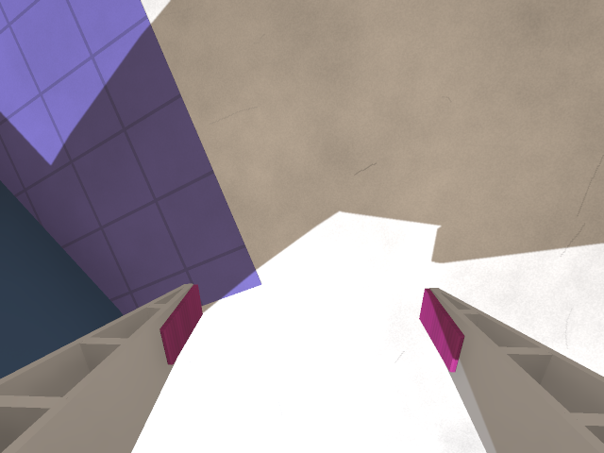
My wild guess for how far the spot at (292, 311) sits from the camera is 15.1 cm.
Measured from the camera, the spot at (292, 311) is 14.4 cm away.
